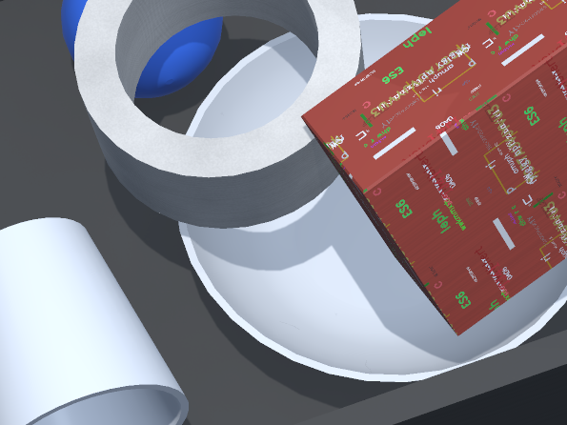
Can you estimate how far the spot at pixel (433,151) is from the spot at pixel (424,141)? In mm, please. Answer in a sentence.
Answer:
Taking depth into account, the spot at pixel (424,141) and the spot at pixel (433,151) are 4 millimetres apart.
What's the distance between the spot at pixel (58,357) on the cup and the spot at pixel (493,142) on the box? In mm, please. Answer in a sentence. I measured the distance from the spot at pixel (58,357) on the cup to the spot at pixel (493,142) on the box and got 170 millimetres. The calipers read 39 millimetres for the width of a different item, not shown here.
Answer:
In the real scene, the spot at pixel (58,357) on the cup and the spot at pixel (493,142) on the box are separated by 170 millimetres, point to point.
